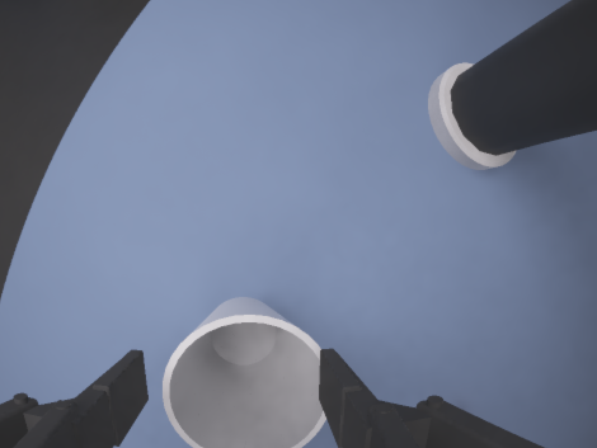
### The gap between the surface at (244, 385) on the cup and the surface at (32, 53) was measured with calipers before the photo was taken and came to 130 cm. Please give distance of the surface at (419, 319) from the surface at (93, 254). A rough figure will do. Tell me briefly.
28 cm

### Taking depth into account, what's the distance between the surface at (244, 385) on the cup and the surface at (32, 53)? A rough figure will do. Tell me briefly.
It's 130 cm, as stated.

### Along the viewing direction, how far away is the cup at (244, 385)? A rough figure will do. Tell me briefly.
The depth is 22 cm.

